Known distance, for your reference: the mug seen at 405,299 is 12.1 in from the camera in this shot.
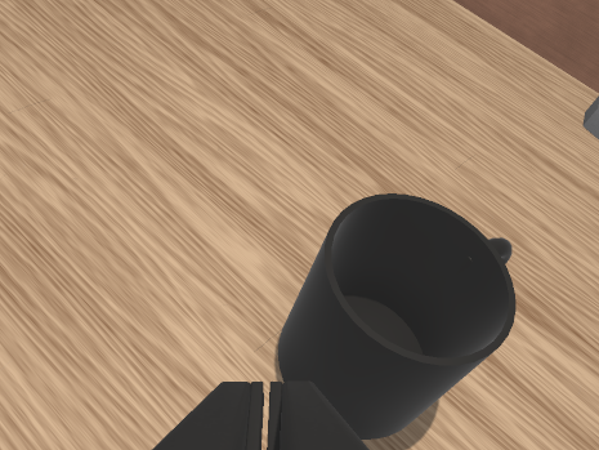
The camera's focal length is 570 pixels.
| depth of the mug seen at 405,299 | 12.1 in. |
